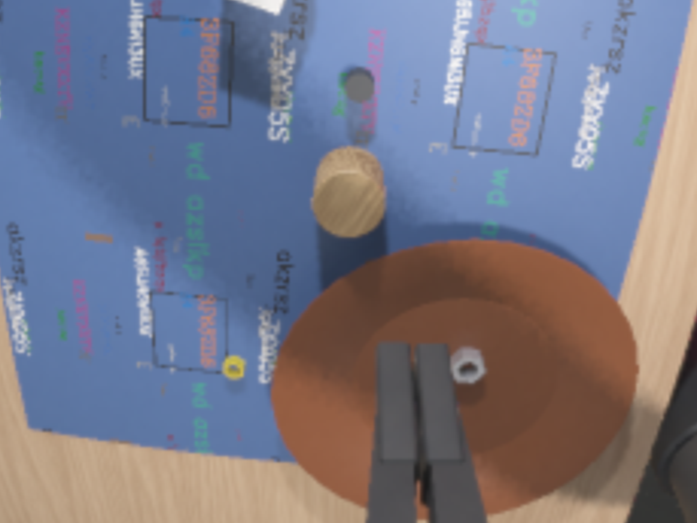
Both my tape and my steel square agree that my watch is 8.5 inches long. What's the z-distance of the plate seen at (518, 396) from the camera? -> Roughly 19.4 inches.
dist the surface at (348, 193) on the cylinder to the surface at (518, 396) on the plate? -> About 7.8 inches.
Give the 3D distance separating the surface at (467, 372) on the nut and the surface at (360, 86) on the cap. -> approx 7.8 inches
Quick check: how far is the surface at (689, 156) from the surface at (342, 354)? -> Just about 9.5 inches.
